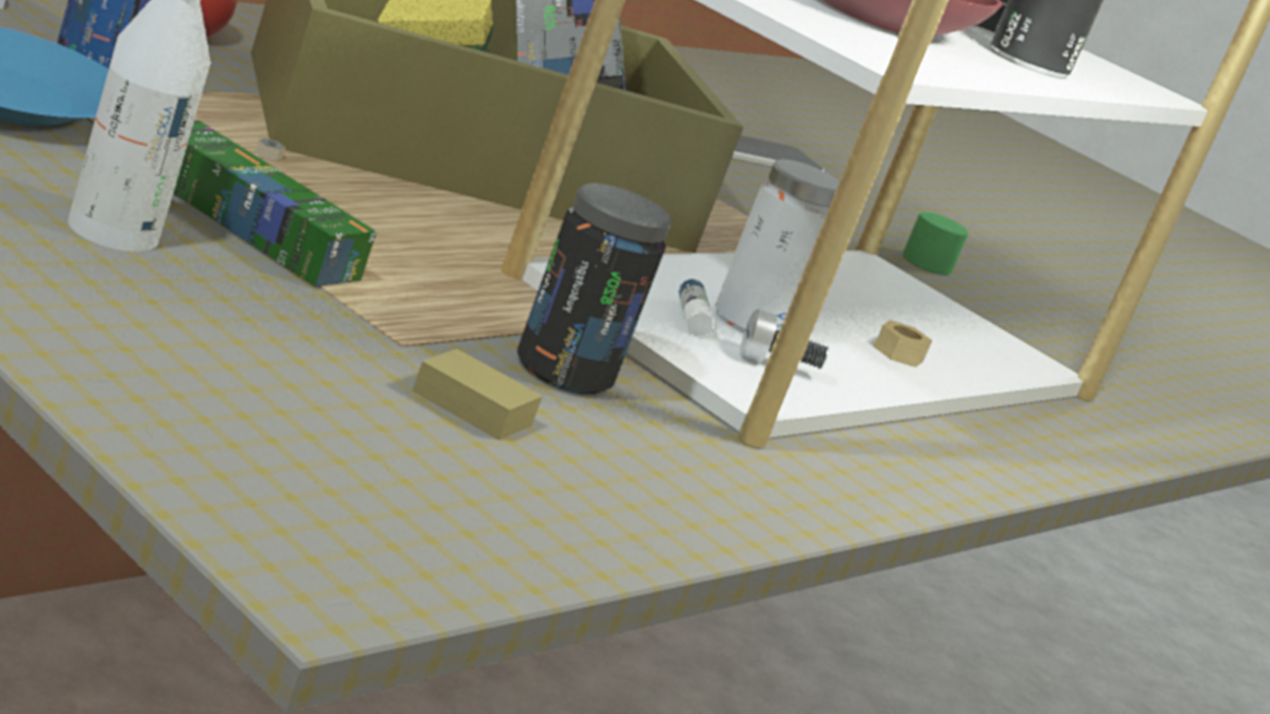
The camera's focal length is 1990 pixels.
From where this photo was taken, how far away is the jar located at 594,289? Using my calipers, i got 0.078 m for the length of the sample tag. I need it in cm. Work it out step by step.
True size ≈ 14.0 cm
Edge pixels: (559, 387), (629, 191)
Apparent size = √((629 − 559)² + (387 − 191)²) = 208 px
Distance from the camera = focal length × true size / apparent size = 1990 × 14.0 / 208 = 133.9 cm
